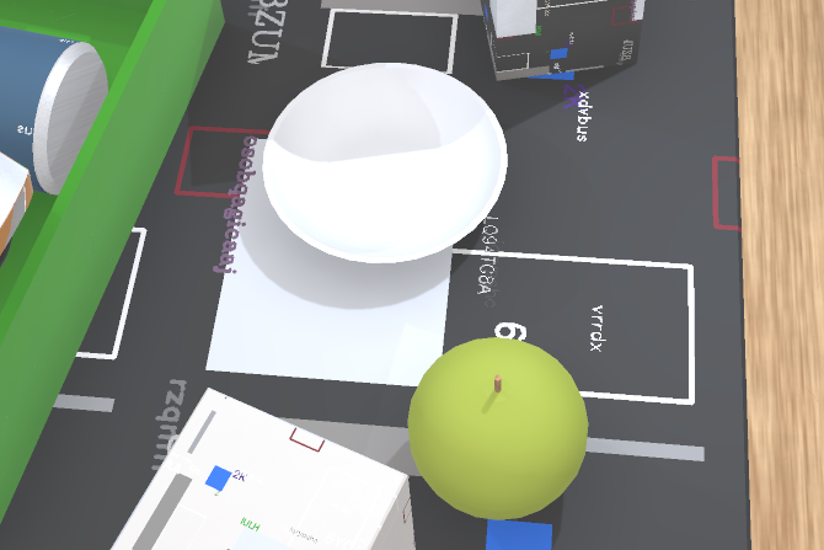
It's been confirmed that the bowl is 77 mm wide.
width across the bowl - 77 mm
